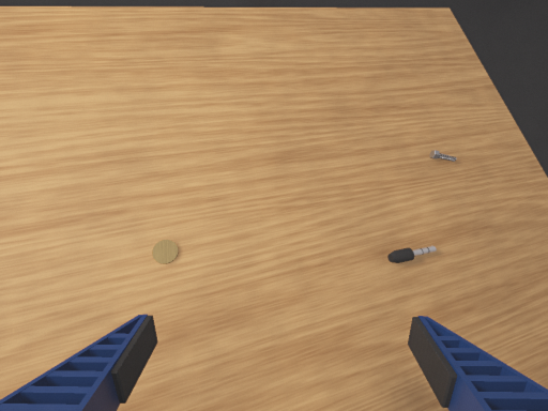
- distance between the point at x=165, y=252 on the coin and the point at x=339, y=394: 18.8 centimetres.
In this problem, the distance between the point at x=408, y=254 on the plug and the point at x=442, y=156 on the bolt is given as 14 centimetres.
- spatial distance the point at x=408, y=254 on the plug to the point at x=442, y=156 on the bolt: 14 centimetres.
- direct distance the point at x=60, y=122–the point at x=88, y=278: 15.3 centimetres.
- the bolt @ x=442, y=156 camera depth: 33 centimetres.
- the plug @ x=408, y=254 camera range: 27.2 centimetres.
